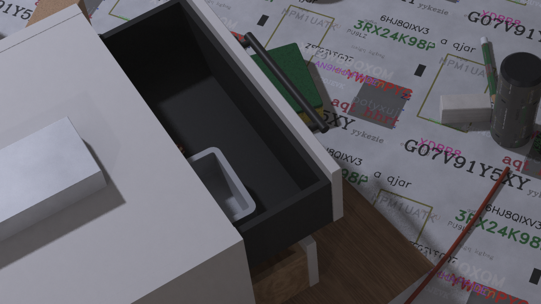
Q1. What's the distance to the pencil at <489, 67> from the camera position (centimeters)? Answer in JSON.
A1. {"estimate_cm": 140.8}

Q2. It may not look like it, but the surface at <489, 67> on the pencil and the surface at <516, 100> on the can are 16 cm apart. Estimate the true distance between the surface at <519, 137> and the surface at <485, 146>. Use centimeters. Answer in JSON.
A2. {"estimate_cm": 4.9}

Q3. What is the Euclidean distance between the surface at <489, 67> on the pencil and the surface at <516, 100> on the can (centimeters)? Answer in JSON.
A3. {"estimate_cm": 16}

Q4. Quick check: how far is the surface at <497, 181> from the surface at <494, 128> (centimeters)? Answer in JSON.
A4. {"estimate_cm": 7}

